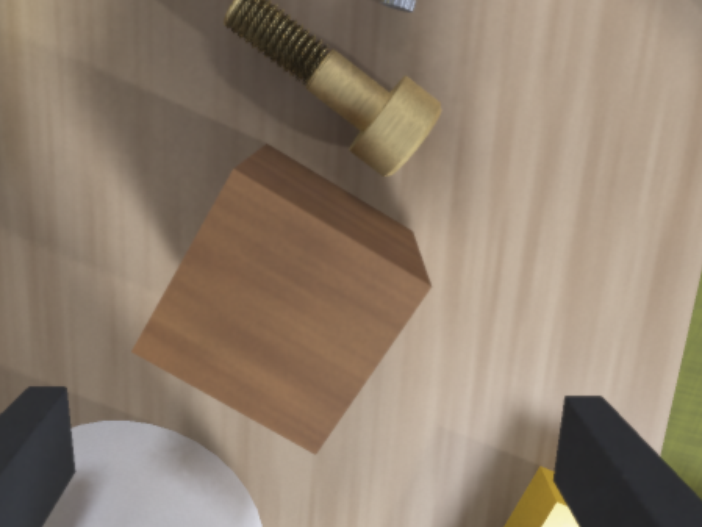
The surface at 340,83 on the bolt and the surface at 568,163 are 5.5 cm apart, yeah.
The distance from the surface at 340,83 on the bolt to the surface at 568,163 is 5.5 cm.
